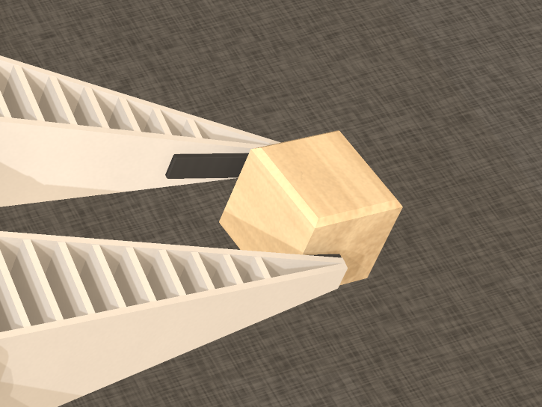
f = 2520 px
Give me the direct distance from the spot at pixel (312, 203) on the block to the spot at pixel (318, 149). 1.8cm
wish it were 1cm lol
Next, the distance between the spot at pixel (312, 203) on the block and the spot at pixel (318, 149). 1.8cm
